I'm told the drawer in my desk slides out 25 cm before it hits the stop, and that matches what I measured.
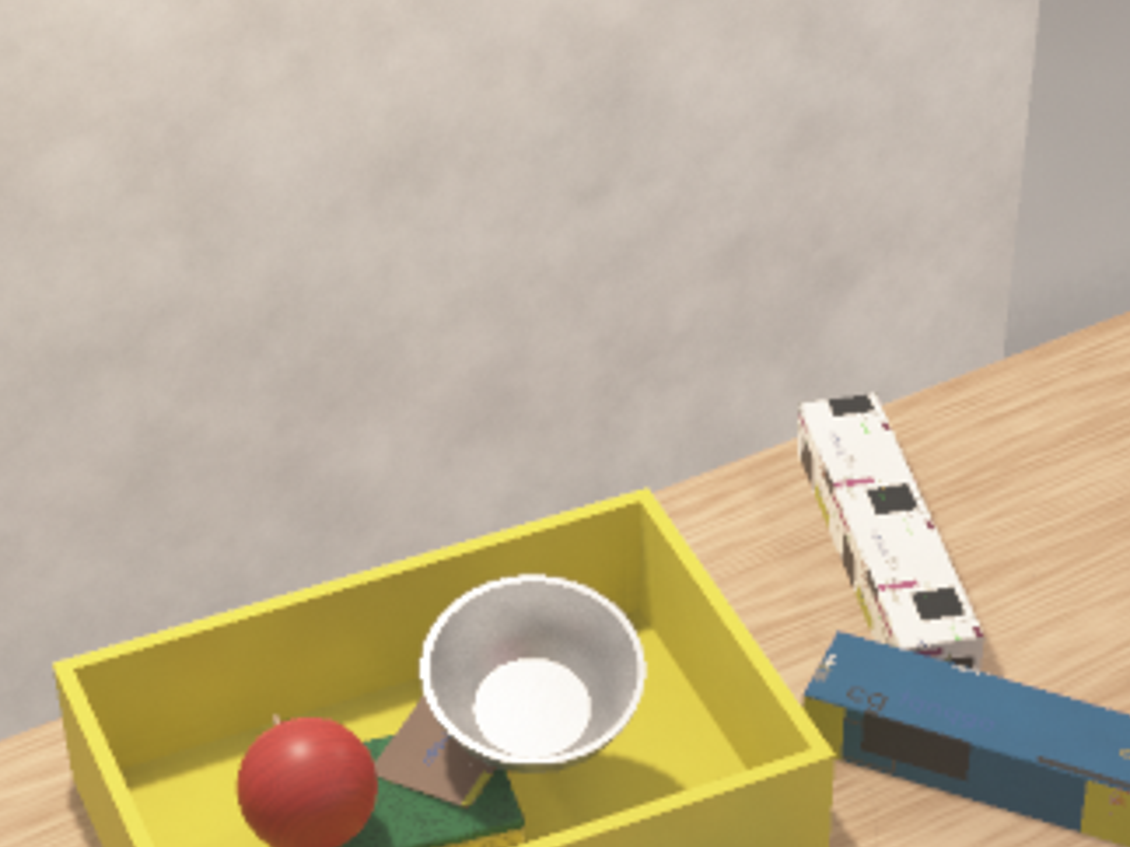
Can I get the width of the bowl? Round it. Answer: 10 cm.
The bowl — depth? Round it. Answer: 143 cm.
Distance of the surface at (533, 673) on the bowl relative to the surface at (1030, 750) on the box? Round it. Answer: 23 cm.
